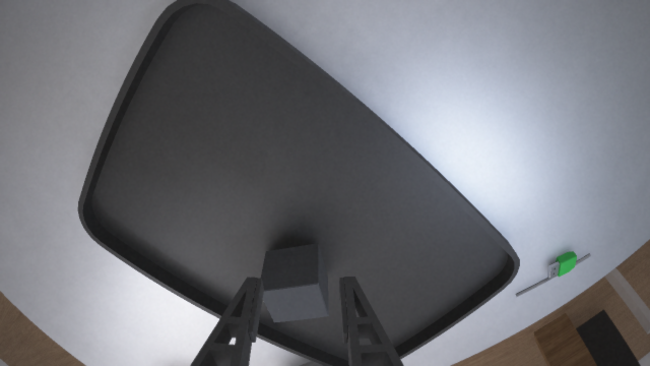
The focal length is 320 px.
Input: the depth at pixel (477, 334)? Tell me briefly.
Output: Estimated at 0.254 m.
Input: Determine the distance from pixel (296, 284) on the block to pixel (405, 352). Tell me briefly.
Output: Straight line: 0.139 m.
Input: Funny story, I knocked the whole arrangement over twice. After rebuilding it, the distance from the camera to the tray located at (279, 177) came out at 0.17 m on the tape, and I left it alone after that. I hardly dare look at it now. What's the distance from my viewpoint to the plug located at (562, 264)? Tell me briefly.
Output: The depth is 0.204 m.
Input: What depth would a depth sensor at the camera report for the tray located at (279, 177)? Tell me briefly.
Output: The depth is 0.17 m.
